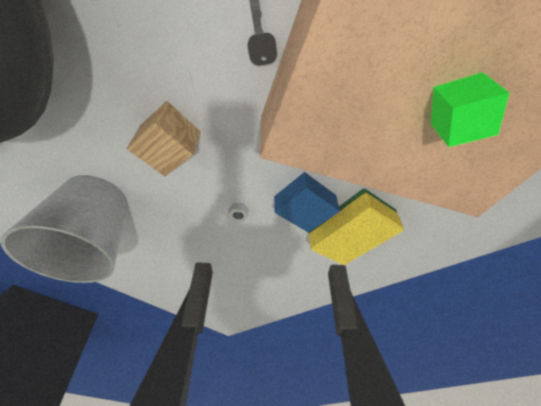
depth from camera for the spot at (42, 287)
About 166.4 cm

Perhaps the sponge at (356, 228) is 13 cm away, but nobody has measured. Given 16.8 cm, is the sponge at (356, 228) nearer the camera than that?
No

